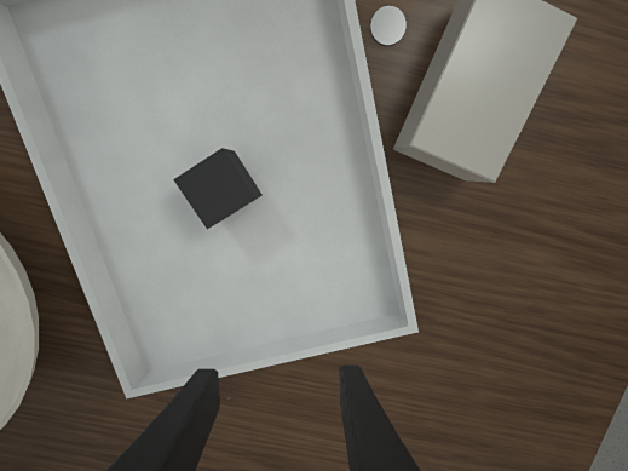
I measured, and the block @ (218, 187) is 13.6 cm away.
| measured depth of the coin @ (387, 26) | 14.9 cm |
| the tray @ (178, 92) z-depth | 15.1 cm |
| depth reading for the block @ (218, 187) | 13.6 cm |
